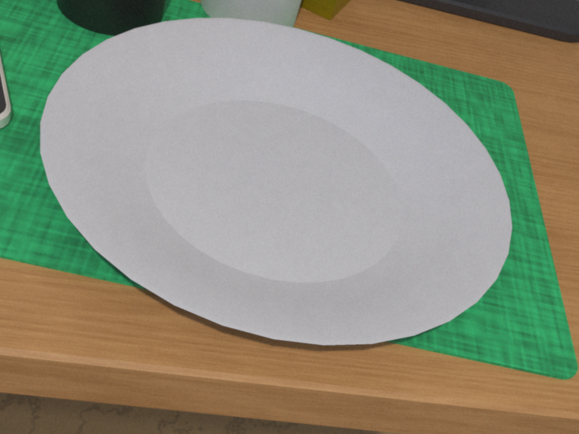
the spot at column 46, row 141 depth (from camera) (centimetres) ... 34
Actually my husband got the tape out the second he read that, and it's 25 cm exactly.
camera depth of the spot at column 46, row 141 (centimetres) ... 25
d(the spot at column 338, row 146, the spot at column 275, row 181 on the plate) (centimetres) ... 4
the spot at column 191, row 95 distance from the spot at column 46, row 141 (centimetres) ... 7
